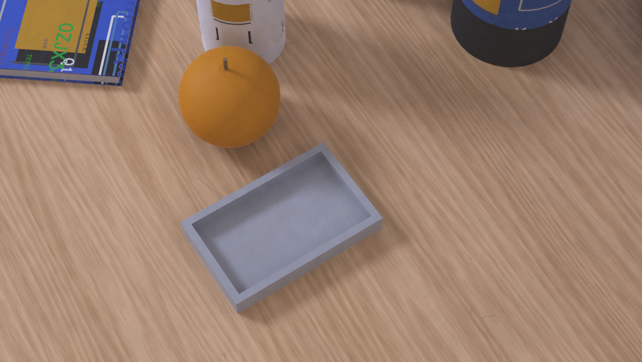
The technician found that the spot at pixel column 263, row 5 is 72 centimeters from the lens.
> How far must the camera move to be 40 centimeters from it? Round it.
32 centimeters
